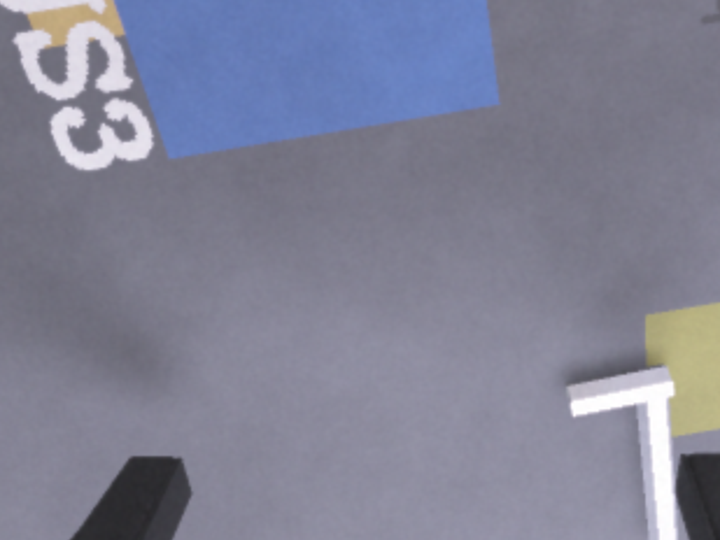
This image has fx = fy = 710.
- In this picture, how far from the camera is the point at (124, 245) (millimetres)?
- I'd say 147 mm.
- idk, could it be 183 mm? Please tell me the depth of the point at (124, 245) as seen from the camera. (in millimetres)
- Approximately 147 mm.
